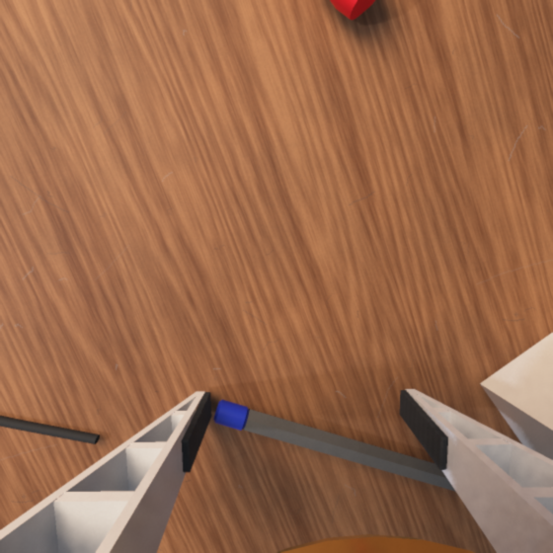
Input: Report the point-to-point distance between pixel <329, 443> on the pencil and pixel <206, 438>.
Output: 0.048 metres
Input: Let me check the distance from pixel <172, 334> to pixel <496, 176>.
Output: 0.136 metres
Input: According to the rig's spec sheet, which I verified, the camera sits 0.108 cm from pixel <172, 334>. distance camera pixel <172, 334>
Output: It looks closer to 0.108 metres, so I'd double-check that 0.108 cm.
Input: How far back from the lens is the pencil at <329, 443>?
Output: 0.106 metres
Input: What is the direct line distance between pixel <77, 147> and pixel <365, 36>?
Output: 0.11 metres
